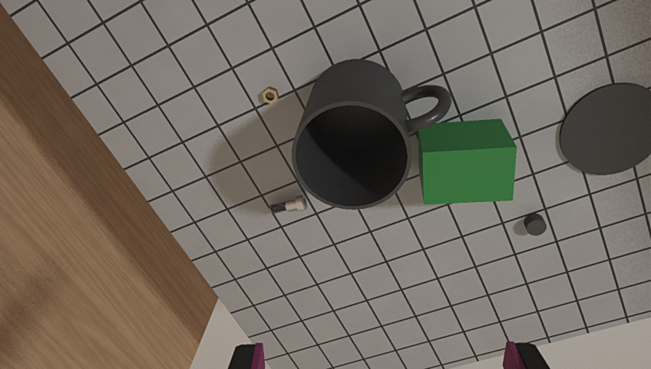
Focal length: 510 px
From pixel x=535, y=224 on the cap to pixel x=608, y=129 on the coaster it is 0.108 m.
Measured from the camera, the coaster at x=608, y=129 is 0.445 m away.
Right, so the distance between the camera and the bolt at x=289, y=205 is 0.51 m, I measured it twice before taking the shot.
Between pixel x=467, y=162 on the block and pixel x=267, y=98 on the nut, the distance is 0.187 m.
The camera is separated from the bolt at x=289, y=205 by 0.51 m.
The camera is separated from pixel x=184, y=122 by 0.49 m.
